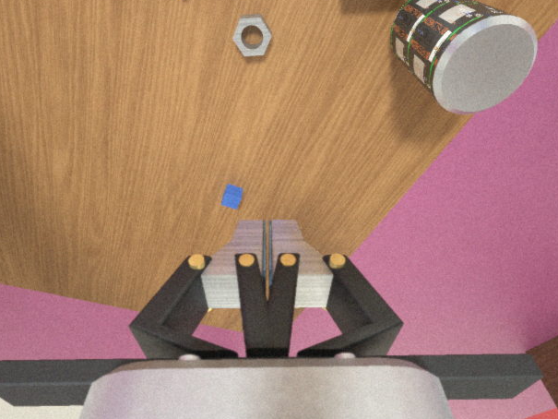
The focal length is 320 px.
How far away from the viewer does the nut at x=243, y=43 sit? 30.8 cm.
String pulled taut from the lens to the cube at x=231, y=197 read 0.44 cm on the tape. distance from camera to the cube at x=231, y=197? Roughly 42.3 cm. The 0.44 cm figure must have the wrong number or unit.
